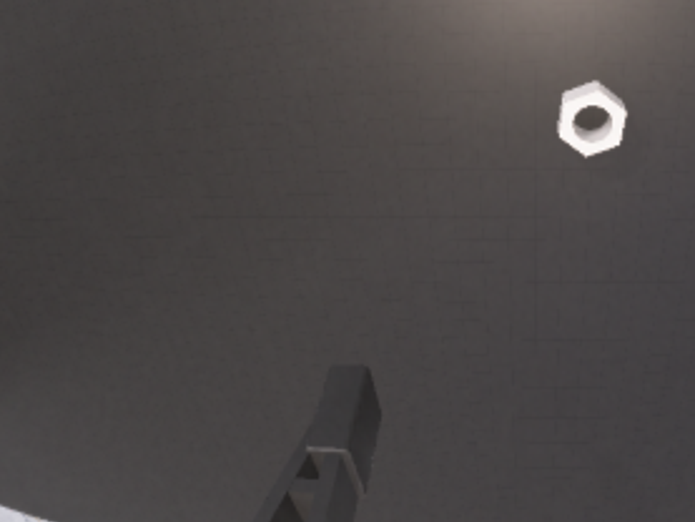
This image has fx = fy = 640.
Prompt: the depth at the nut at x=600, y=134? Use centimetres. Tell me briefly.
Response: About 18.7 cm.

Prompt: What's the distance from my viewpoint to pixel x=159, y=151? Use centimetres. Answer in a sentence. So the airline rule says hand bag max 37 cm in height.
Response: It's roughly 24.2 cm from the lens.

